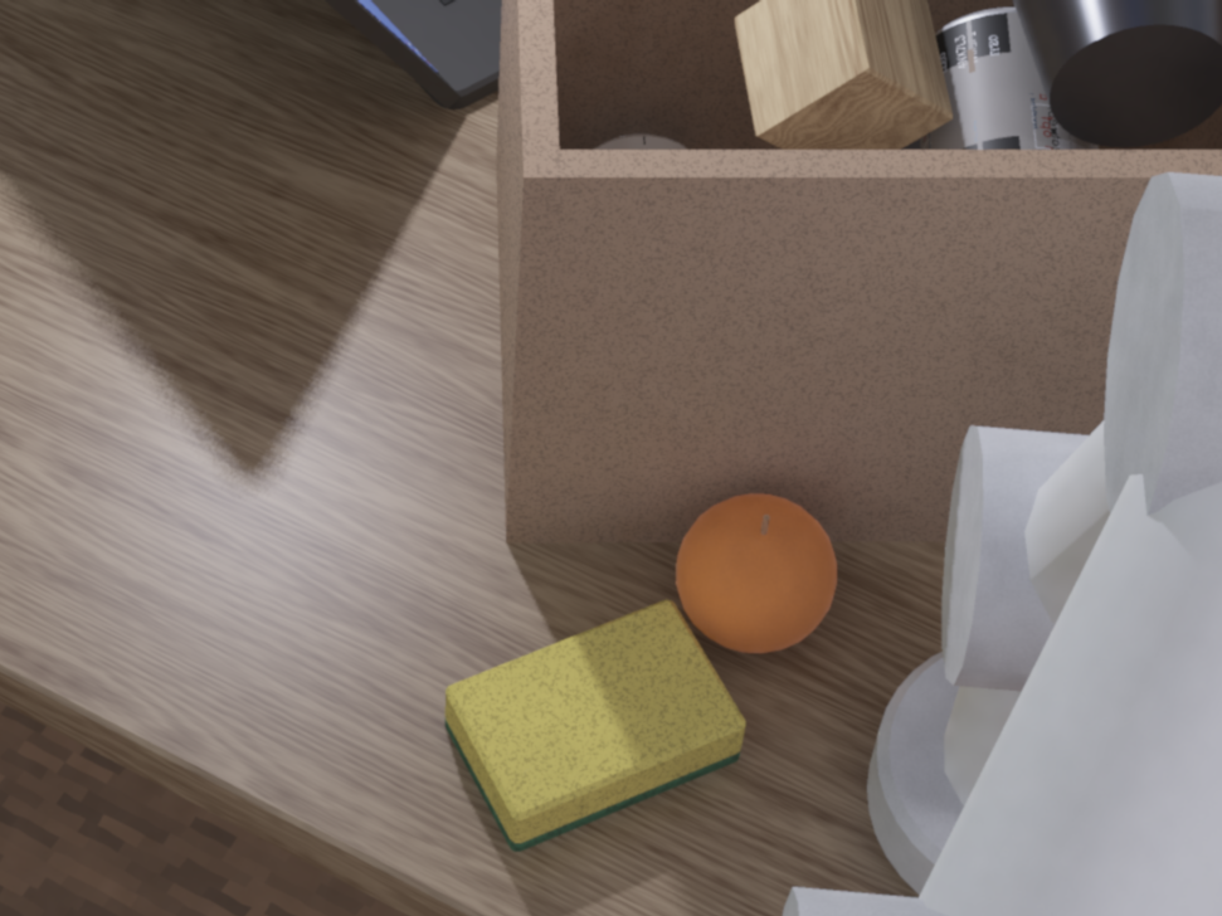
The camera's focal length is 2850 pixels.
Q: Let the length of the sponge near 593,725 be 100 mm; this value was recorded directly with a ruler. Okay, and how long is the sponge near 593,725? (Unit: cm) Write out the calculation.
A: Physical size = 10.0 cm, as given
There's nothing to calculate: the length is 10.0 cm.
